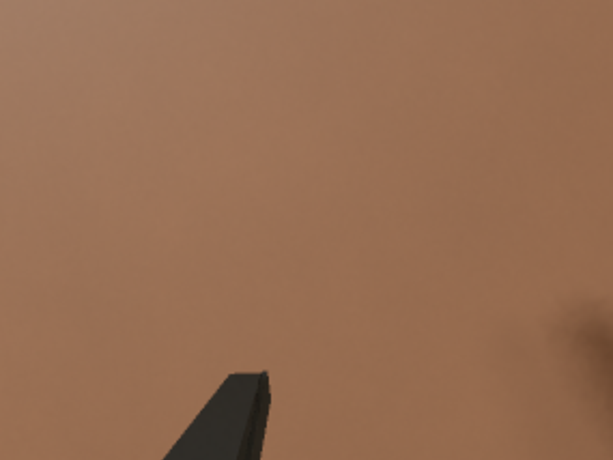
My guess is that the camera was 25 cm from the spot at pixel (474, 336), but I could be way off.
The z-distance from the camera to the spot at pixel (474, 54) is 18.1 cm.
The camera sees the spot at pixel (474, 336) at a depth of 20 cm.
